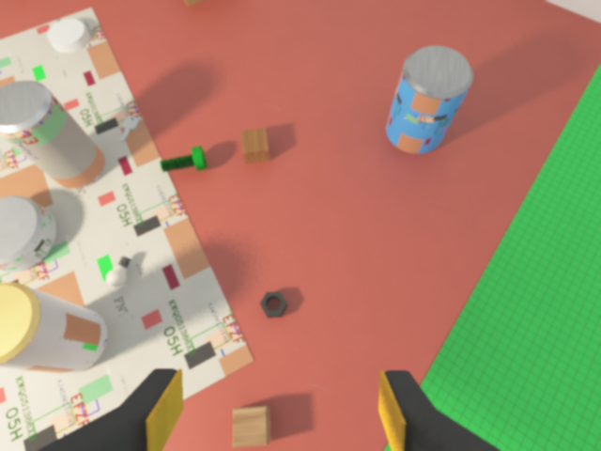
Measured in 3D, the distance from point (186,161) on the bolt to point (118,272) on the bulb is 15.3 centimeters.
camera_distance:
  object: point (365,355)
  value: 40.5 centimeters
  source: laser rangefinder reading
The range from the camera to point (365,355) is 40.5 centimeters.
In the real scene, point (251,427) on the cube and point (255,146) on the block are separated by 30.8 centimeters, point to point.
